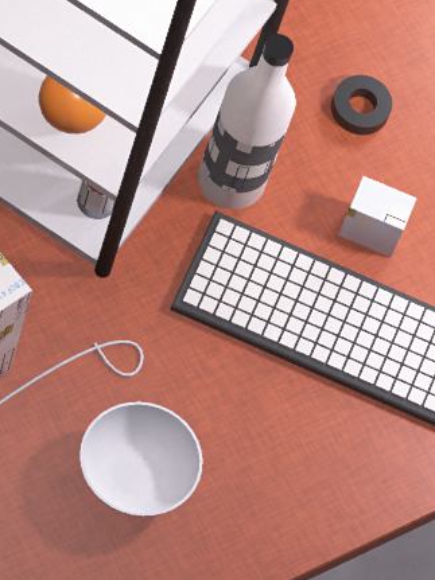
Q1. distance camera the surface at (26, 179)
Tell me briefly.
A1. 4.16 m, roughly.

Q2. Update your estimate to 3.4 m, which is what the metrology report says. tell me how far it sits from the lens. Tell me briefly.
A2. Based on your figure, 3.4 m.

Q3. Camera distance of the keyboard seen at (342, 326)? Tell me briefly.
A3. 3.39 m from the camera.

